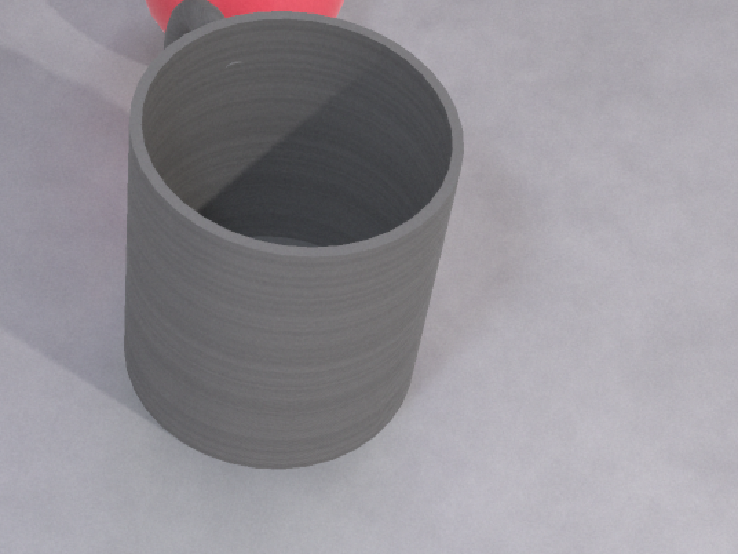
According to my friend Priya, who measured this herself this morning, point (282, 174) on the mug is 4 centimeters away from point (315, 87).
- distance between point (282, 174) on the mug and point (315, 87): 4 centimeters
